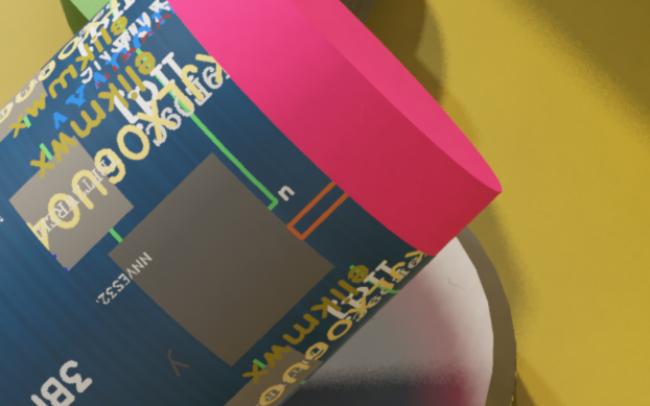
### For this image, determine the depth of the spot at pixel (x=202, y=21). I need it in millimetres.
535mm

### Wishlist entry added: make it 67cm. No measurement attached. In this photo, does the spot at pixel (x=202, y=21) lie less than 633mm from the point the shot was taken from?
Yep

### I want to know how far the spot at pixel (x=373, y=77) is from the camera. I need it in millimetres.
537mm

